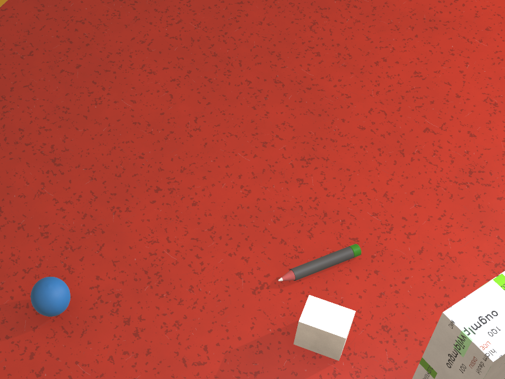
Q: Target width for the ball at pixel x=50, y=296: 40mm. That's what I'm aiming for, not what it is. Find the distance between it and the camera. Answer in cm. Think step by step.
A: Actual size: about 4.2 cm
Edges: (30, 296), (70, 296)
Size in pixels = 70 - 30 = 40 px
Focal length: about 950 px
Distance from the camera = focal length * actual size / size in pixels = 950 * 4.2 / 40 = 99.8 cm
